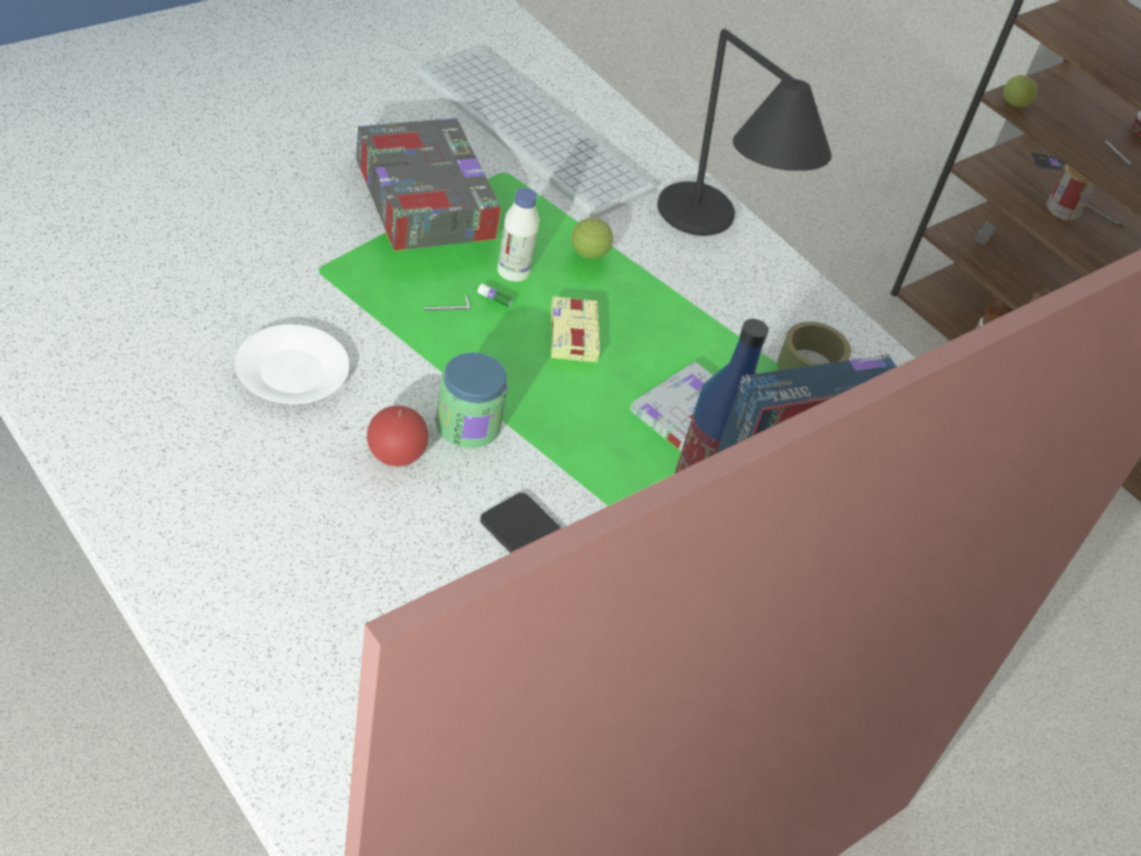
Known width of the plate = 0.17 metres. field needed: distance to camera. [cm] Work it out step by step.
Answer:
True span ≈ 17.0 cm (as stated)
Edges: (235, 363), (348, 363)
Span in pixels = 348 − 235 = 113 px
Focal length ≈ 1440 px
Depth = focal length × true span / span in pixels = 1440 × 17.0 / 113 = 216.6 cm
